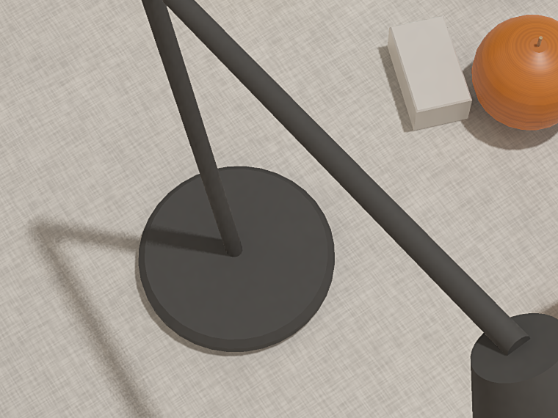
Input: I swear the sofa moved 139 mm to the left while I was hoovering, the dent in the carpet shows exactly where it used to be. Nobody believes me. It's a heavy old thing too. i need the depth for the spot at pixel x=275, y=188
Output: 940 mm.
